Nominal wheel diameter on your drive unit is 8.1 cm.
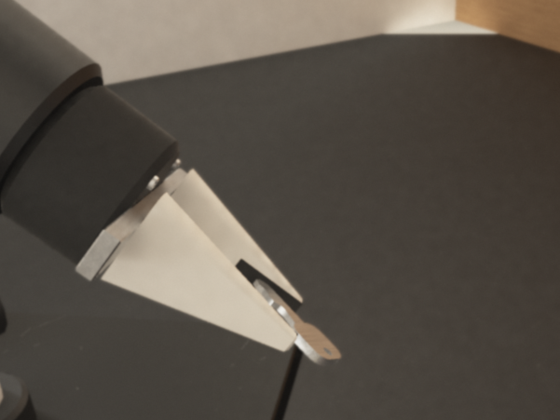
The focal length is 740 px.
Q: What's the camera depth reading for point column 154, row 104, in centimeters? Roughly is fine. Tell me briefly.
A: Measured from the camera, point column 154, row 104 is 356 cm away.
